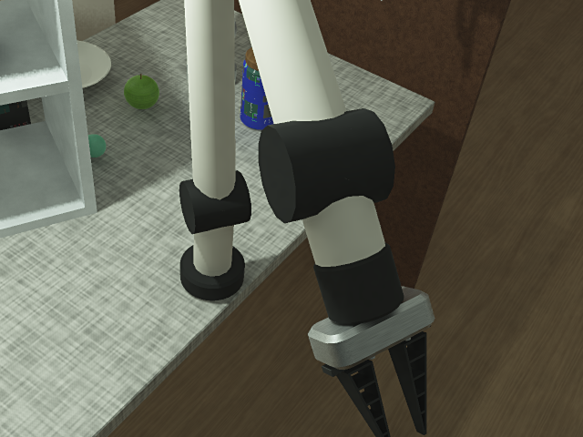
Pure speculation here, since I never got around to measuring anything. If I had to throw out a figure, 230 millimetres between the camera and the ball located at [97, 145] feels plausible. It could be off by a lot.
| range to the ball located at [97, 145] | 1243 millimetres |
